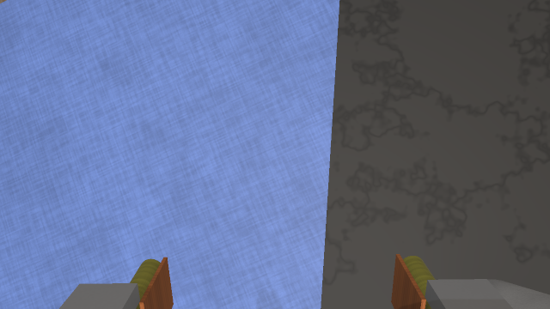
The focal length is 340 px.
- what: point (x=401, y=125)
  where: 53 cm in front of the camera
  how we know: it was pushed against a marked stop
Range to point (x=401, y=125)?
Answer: 53 cm
